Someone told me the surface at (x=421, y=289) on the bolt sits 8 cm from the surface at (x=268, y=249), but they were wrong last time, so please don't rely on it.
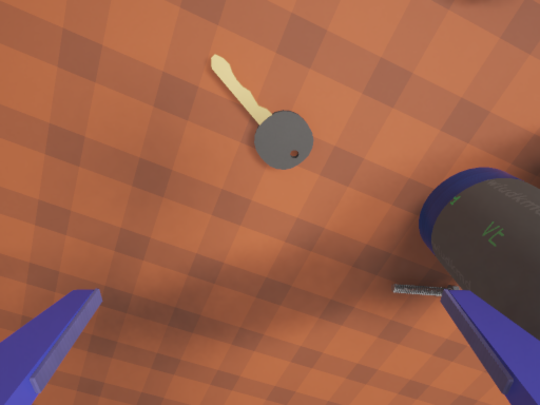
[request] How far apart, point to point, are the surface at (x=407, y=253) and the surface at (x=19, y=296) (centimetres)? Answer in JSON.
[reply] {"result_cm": 22.3}
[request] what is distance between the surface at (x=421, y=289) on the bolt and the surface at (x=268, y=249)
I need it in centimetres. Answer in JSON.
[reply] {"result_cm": 8.9}
